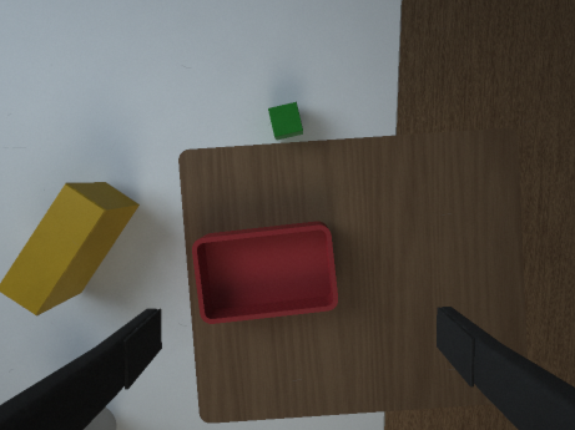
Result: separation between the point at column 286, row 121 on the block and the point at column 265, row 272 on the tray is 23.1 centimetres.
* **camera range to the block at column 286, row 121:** 43.2 centimetres
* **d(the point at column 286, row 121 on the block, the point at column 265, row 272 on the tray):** 23.1 centimetres
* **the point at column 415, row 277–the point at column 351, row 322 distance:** 12.4 centimetres
